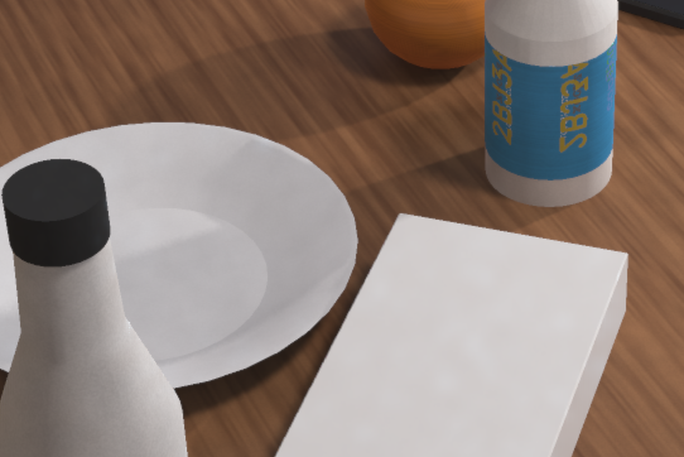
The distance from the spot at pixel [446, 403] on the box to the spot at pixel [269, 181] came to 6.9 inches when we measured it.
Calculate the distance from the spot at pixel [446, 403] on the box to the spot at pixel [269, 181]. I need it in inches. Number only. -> 6.9
